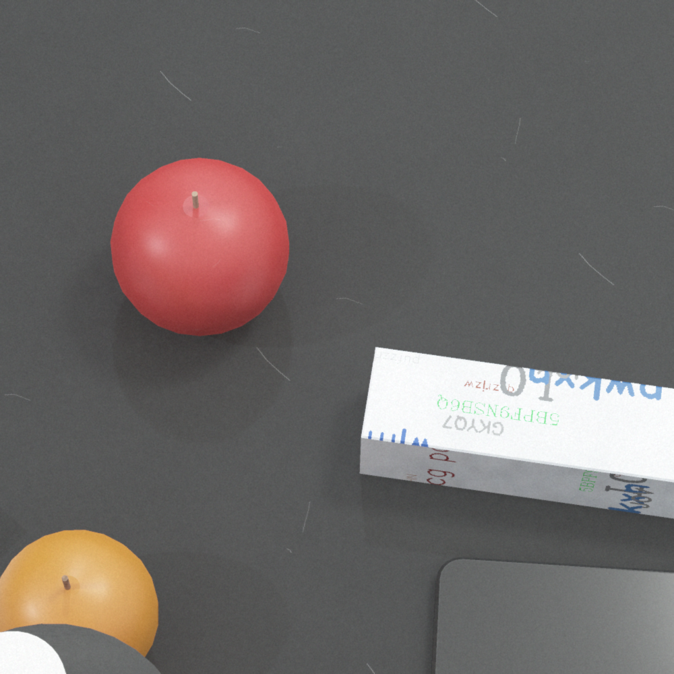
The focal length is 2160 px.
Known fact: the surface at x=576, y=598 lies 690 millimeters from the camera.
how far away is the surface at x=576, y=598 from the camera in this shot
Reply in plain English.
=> According to the information above, 690 millimeters.
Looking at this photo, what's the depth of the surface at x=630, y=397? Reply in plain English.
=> That's 695 millimeters.
